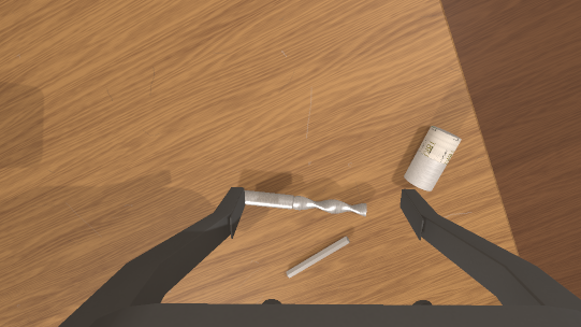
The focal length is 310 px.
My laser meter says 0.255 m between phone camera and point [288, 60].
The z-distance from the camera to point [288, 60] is 0.255 m.
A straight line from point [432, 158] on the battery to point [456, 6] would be 0.739 m long.
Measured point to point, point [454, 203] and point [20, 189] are 0.413 m apart.
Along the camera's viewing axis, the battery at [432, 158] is 0.249 m out.
